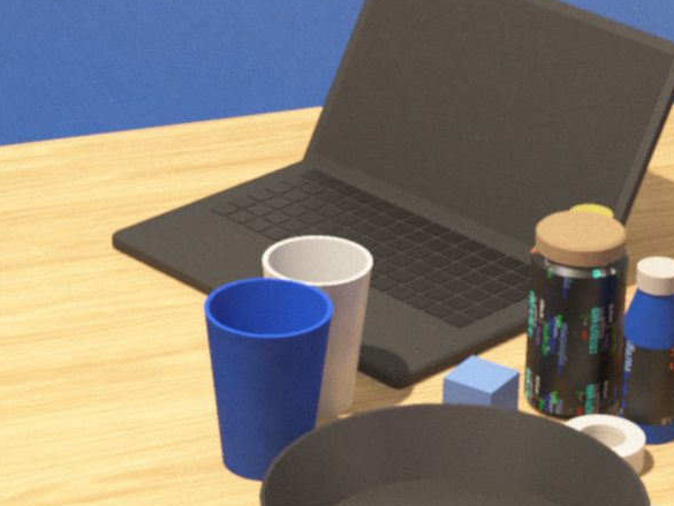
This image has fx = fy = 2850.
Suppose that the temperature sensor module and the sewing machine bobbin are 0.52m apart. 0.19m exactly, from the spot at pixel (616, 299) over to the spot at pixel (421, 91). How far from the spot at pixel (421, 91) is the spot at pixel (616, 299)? 0.19m
